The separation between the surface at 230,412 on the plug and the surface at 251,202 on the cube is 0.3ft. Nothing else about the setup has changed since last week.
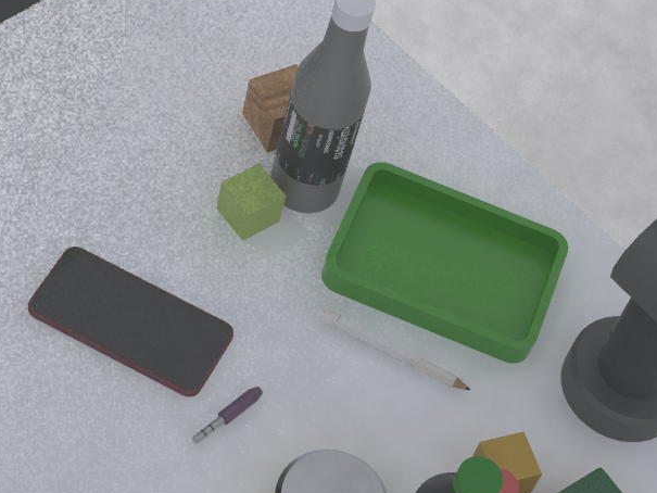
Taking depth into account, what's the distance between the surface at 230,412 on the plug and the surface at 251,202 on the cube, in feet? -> 0.3ft
